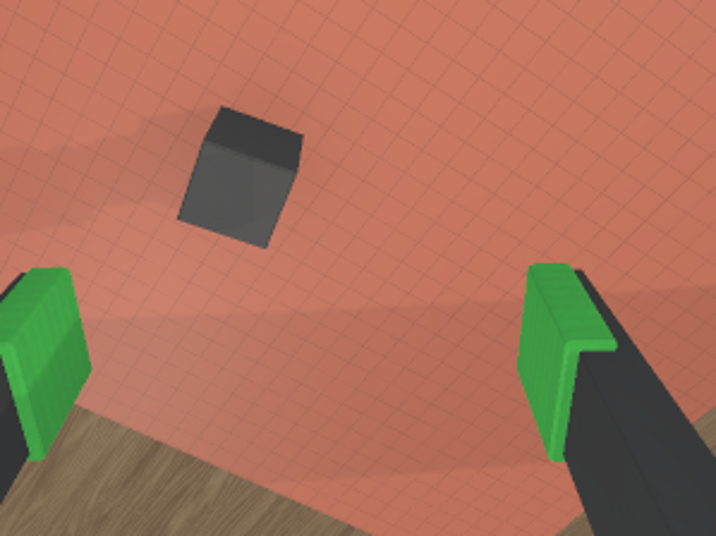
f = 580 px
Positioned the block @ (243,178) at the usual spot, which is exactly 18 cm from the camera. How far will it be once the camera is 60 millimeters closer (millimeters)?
120
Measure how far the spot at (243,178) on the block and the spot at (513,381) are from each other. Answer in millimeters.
160
